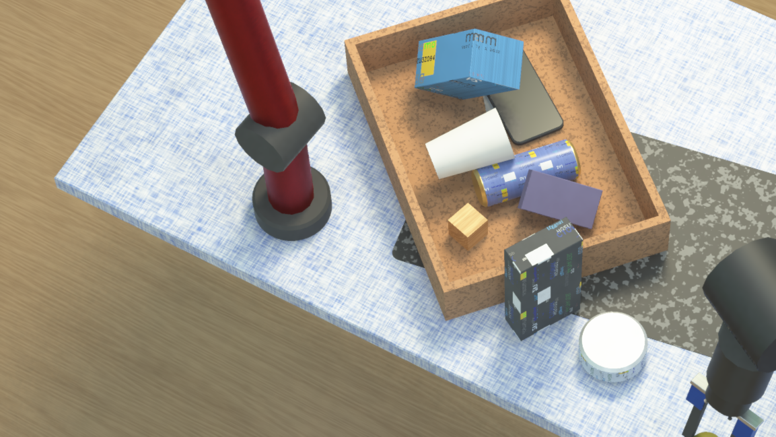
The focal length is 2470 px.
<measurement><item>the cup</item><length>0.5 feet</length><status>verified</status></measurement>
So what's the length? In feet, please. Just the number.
0.5
